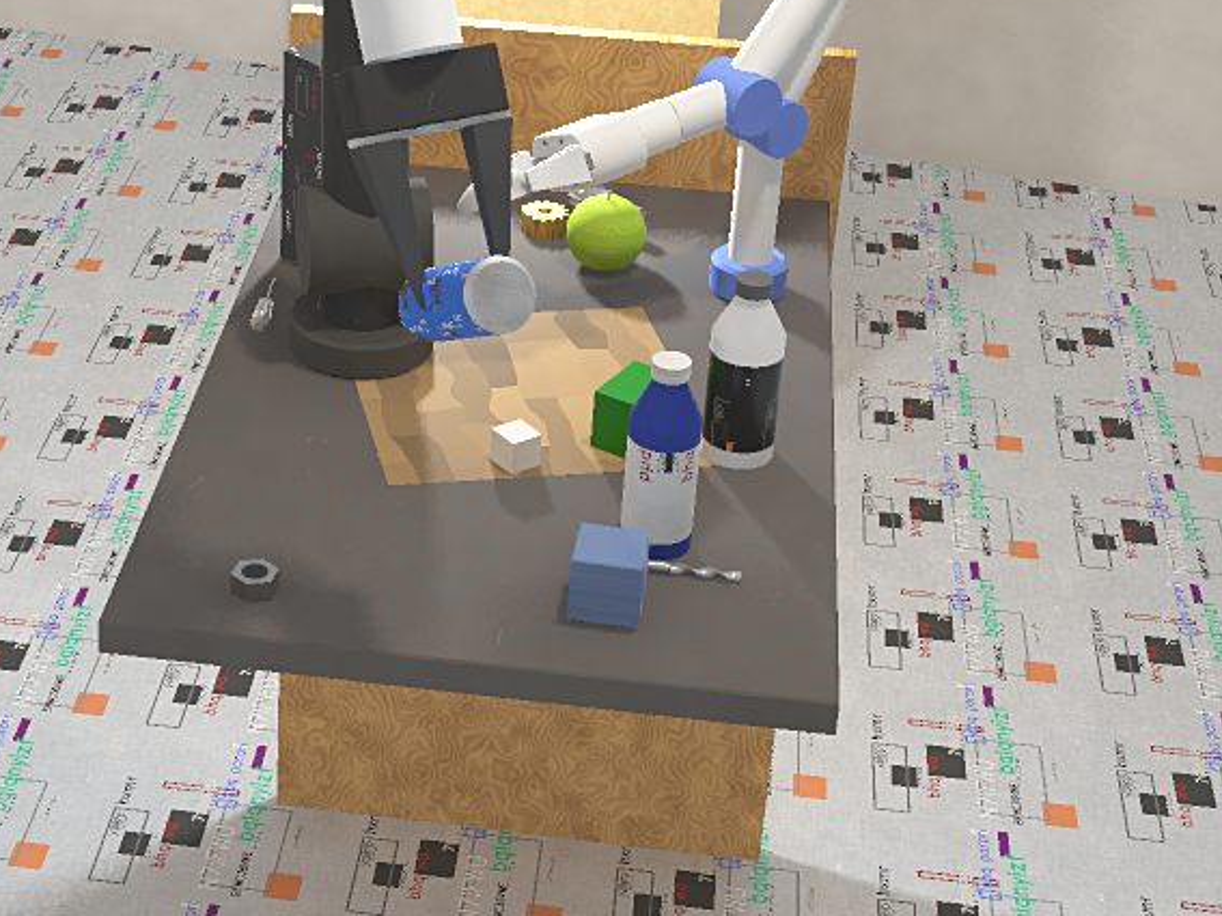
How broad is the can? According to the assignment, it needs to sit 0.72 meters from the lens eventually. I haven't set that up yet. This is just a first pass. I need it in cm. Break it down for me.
Distance from the camera ≈ 177.1 cm
Edges: (461, 263), (473, 338)
Apparent size = √((473 - 461)² + (338 - 263)²) = 76 px
Focal length ≈ 2620 px
True size = distance from the camera × apparent size / focal length = 177.1 × 76 / 2620 = 5.1 cm
